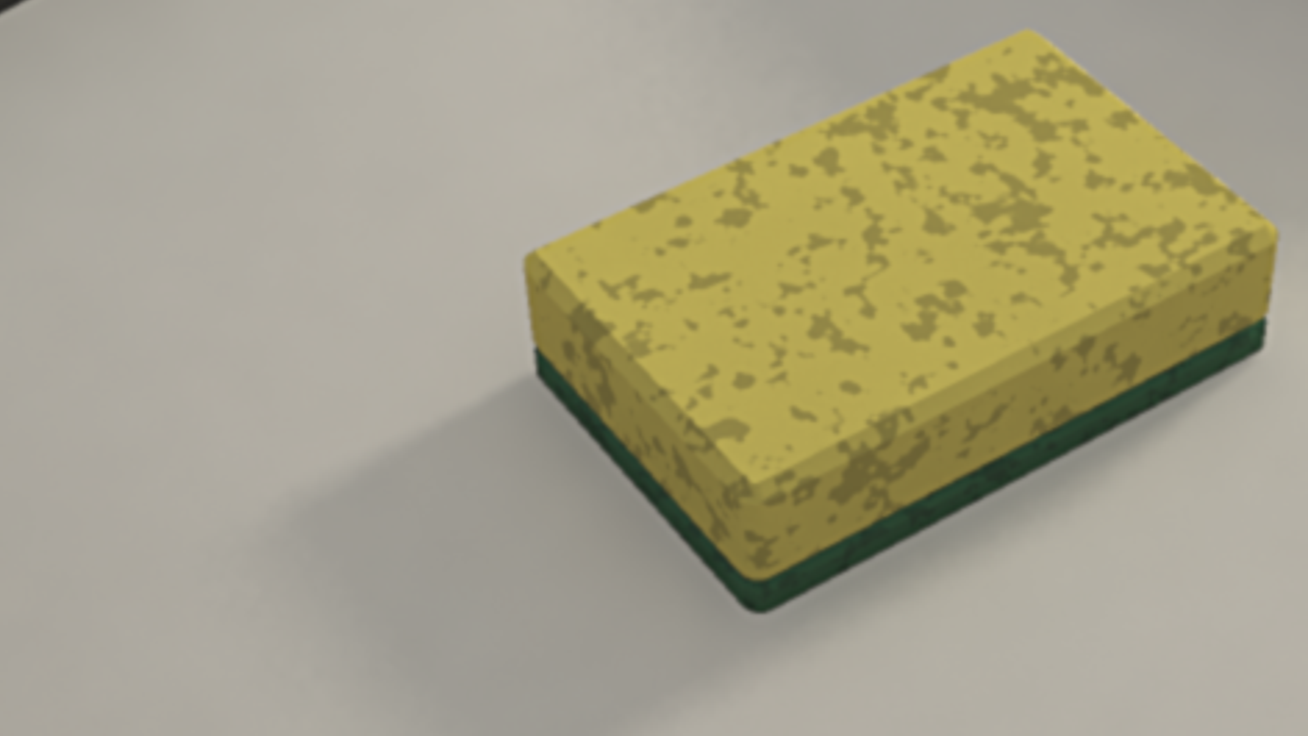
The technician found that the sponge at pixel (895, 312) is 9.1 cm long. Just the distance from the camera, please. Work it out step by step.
Physical size = 9.1 cm (from the question)
Edges: (608, 454), (1179, 150)
Apparent size = sqrt((1179 - 608)^2 + (454 - 150)^2) = 647 px
Focal length: about 2790 px
Distance from the camera = focal length * physical size / apparent size = 2790 * 9.1 / 647 = 39.2 cm
